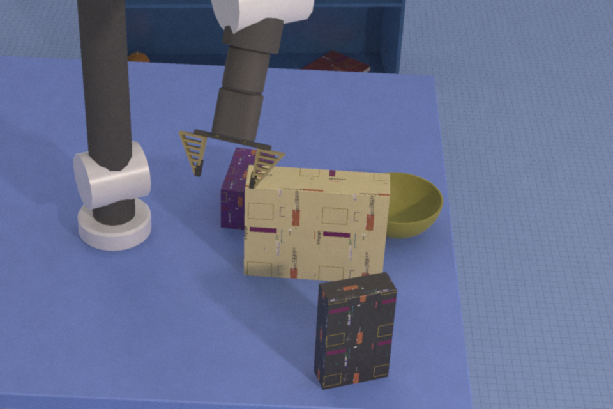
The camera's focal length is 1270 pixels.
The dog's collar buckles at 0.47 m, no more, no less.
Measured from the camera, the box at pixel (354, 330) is 1.74 m away.
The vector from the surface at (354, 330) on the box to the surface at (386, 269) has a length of 0.29 m.
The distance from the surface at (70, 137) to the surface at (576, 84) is 1.97 m.
